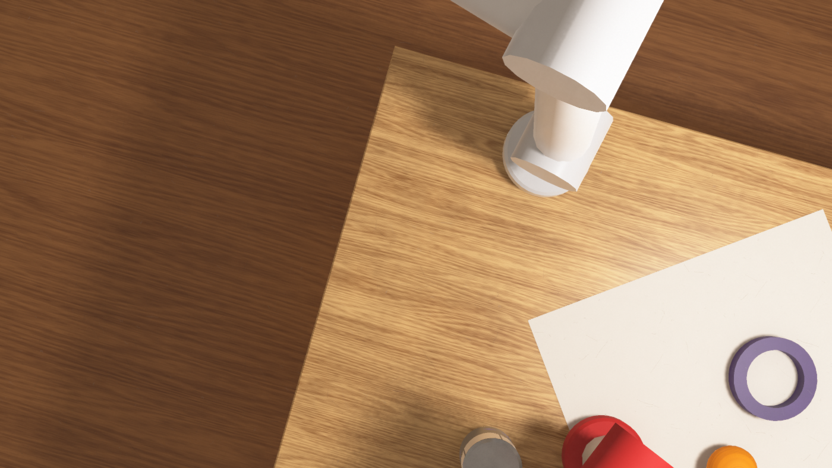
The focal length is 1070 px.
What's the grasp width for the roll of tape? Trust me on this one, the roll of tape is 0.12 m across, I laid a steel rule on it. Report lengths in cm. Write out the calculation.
Physical span ≈ 12.0 cm, as given
So the width is 12.0 cm.
